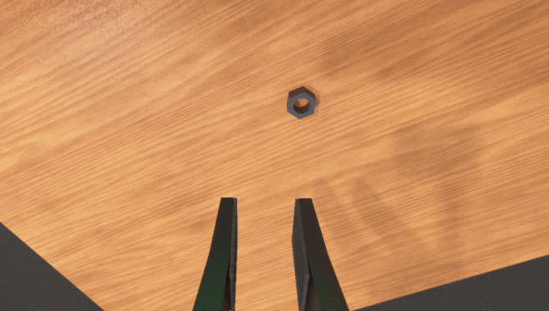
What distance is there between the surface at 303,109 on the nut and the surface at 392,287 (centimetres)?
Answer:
approximately 20 centimeters
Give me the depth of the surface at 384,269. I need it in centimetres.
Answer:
approximately 35.8 centimeters
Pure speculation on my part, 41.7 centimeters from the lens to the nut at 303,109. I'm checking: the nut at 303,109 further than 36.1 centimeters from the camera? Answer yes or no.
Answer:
no
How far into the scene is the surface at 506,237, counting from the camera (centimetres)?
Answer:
approximately 34.3 centimeters
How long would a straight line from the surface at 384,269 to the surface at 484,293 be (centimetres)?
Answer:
approximately 135.4 centimeters
